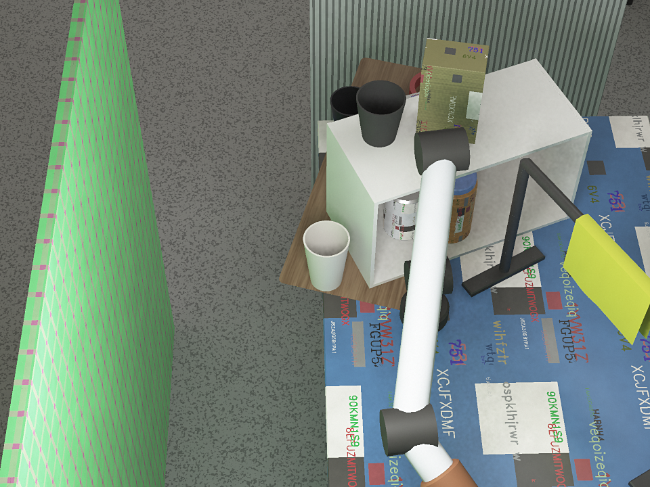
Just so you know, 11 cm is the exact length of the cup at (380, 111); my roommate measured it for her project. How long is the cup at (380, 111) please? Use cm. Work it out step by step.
Actual size = 11.0 cm (given)
There's nothing to calculate: the length is 11.0 cm.
